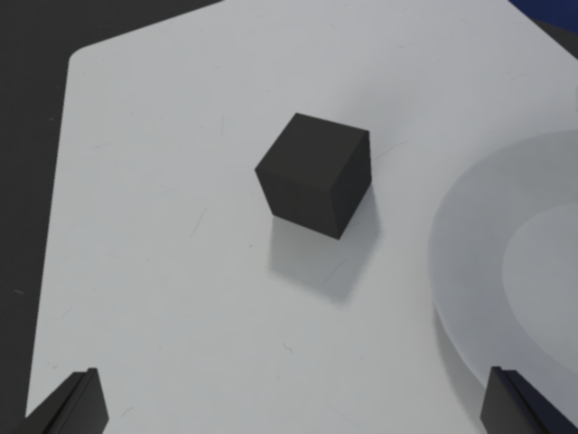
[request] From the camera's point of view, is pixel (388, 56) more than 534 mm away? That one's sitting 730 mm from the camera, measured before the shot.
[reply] yes
